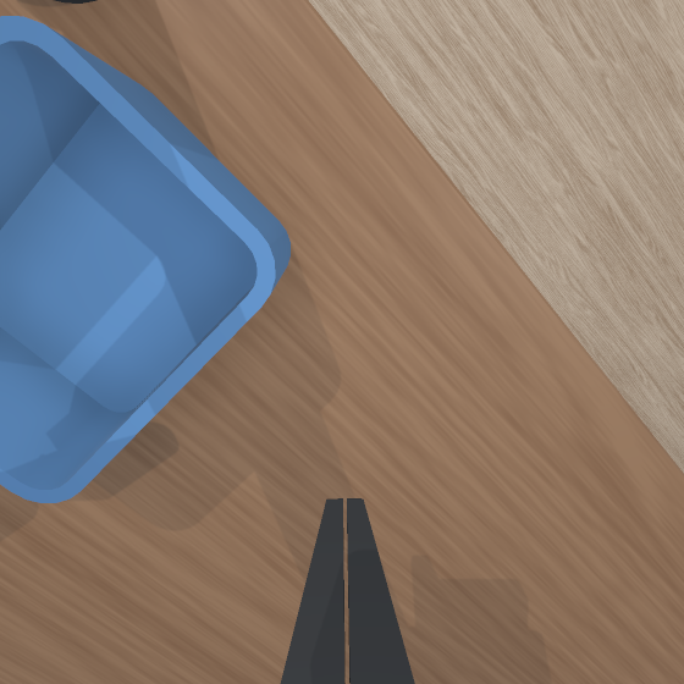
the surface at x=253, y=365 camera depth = 29.4 centimeters.
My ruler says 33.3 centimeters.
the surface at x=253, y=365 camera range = 33.3 centimeters.
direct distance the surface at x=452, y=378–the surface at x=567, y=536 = 18.9 centimeters.
